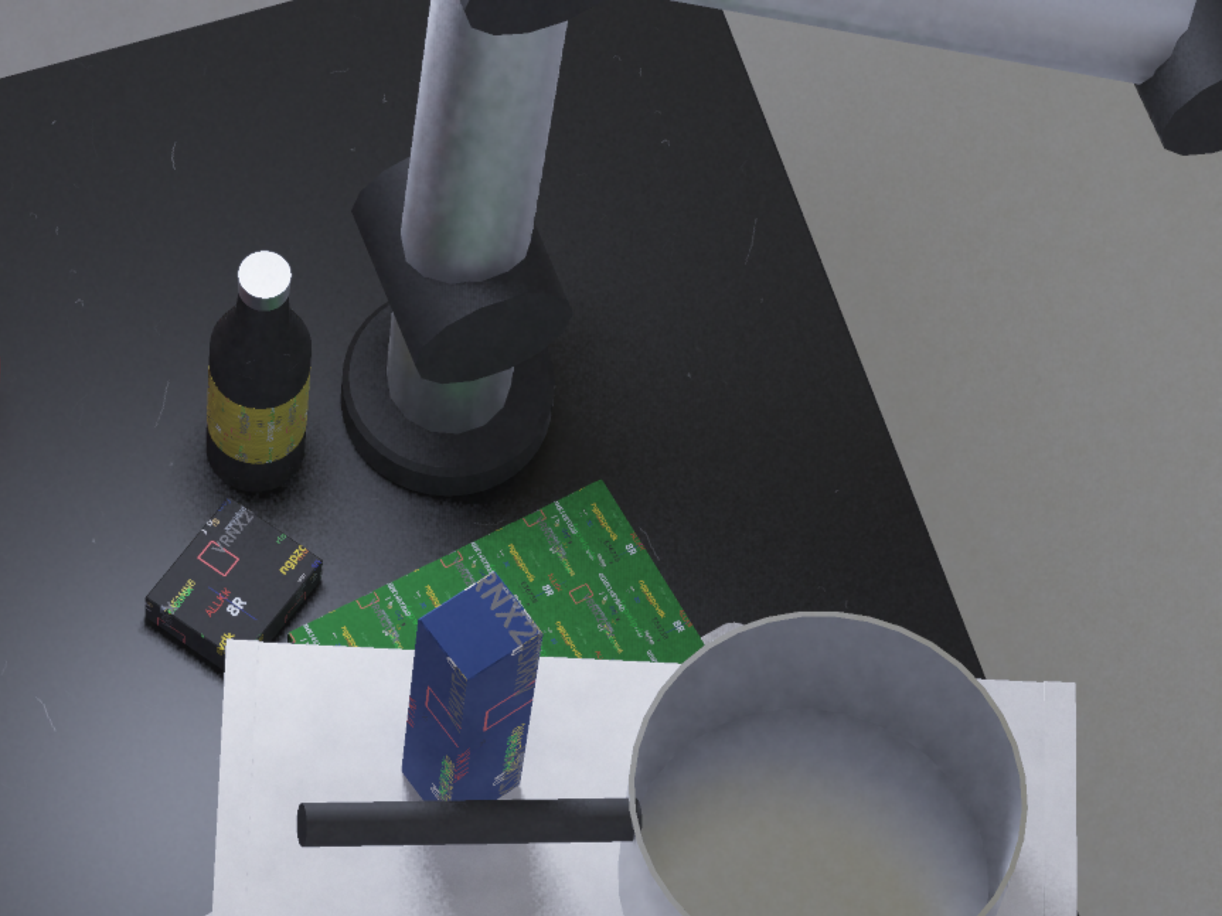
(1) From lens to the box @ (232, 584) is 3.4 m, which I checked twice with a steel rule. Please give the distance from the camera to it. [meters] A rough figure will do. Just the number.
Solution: 3.4
